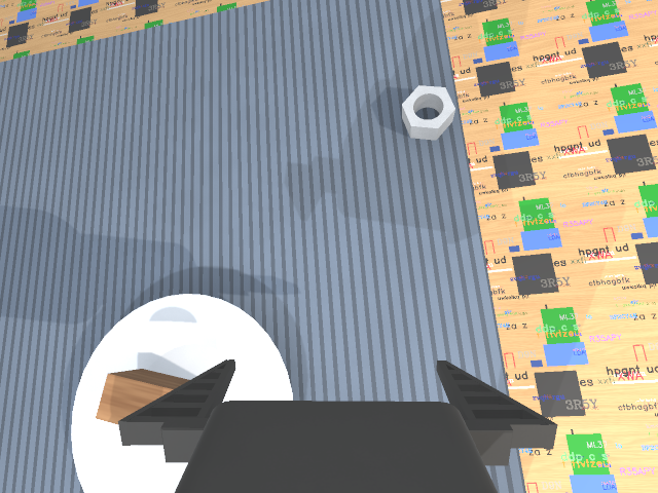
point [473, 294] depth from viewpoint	247 mm
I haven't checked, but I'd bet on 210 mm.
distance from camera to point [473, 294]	247 mm
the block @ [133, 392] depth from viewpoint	234 mm
